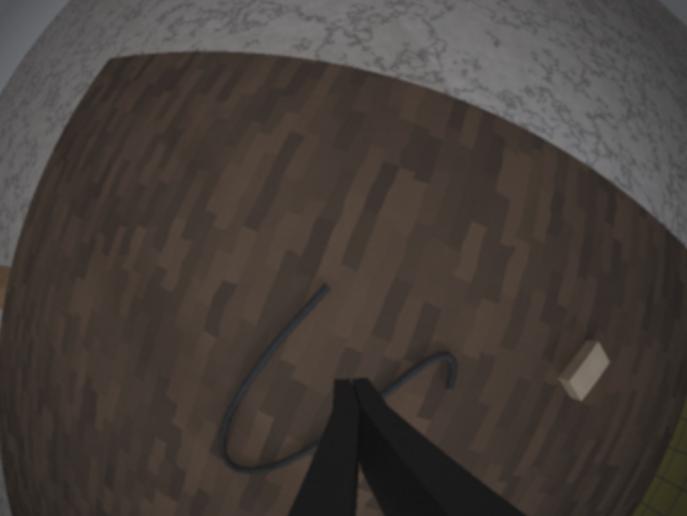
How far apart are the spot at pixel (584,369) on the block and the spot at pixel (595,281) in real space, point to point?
7 cm.

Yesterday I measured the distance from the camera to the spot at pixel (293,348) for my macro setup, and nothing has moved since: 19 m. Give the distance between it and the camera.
Roughly 19 cm. The 19 m figure must have the wrong number or unit.

